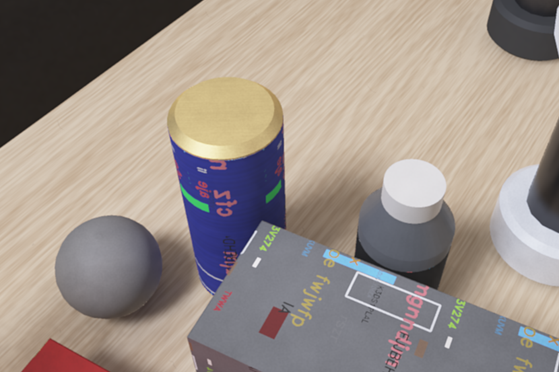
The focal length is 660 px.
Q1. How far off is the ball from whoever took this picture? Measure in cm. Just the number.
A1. 34.1

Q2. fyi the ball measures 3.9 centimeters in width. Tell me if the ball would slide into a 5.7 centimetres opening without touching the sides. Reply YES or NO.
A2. YES

